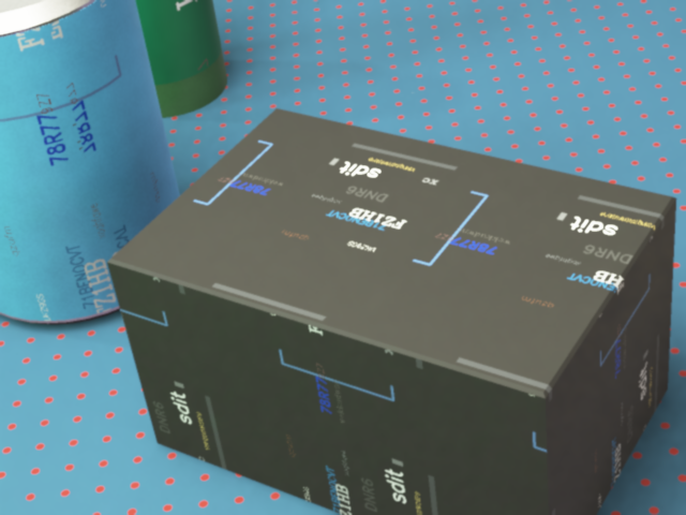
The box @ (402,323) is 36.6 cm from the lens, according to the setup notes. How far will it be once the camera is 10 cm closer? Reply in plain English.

Going by the figure you gave, it's 26.6 cm.

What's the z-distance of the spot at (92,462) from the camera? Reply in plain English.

The range from the camera to the spot at (92,462) is 45 cm.

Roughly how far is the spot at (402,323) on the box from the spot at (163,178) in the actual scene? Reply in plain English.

A straight line from the spot at (402,323) on the box to the spot at (163,178) would be 17 cm long.

